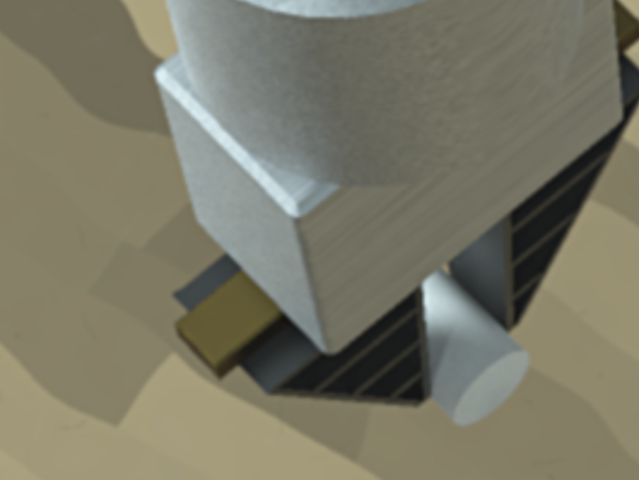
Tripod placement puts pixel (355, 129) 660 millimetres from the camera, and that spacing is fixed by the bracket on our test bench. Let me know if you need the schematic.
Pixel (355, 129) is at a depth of 660 millimetres.
